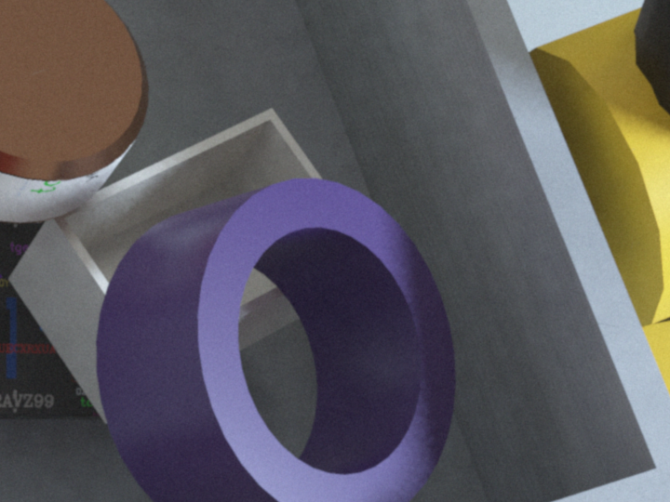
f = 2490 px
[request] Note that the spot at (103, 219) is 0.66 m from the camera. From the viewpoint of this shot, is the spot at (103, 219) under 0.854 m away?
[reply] yes
